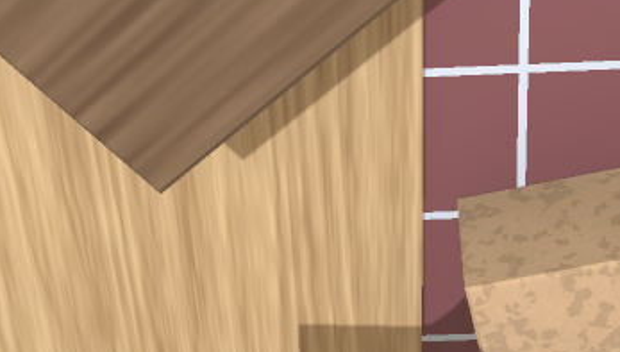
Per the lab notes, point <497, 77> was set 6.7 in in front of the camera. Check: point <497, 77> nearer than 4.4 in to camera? No
